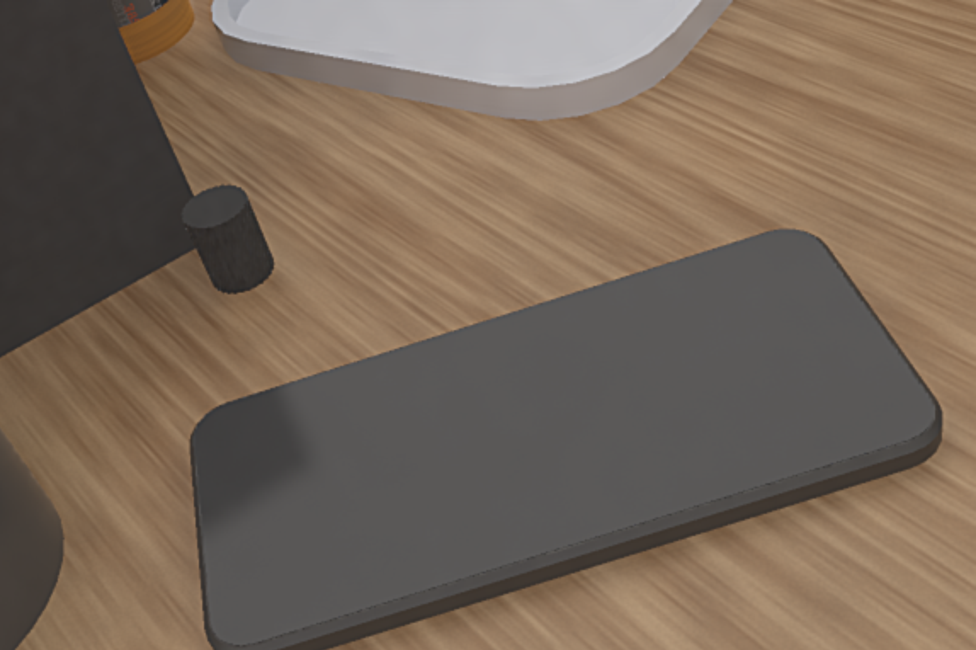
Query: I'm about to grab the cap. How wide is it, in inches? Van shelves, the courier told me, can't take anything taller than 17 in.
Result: 0.7
